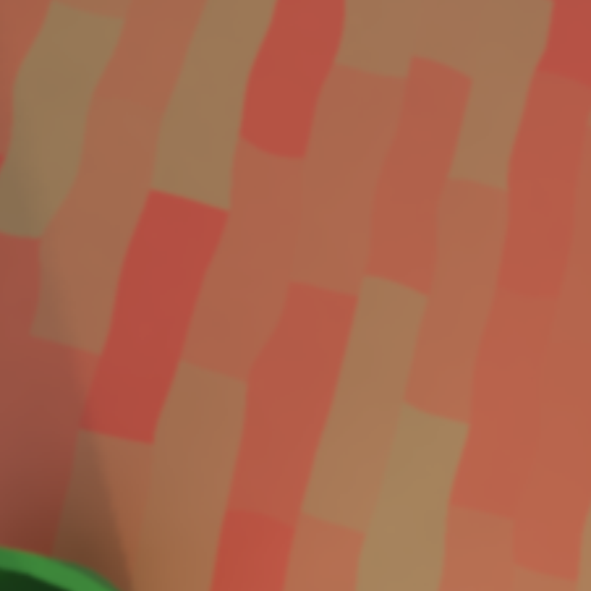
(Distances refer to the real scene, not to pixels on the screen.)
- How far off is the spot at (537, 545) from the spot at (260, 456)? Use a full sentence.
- The direct distance between the spot at (260, 456) and the spot at (537, 545) works out to 9 cm.
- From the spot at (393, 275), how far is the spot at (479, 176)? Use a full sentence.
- The spot at (393, 275) and the spot at (479, 176) are 4.5 cm apart.
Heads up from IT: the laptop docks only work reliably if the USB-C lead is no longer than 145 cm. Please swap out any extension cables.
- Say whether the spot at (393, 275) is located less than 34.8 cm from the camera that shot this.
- Yes.
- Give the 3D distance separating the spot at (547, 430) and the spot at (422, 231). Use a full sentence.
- The straight-line distance between the spot at (547, 430) and the spot at (422, 231) is 7.4 cm.
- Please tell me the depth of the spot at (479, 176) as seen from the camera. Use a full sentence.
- Along the camera's viewing axis, the spot at (479, 176) is 26.8 cm out.
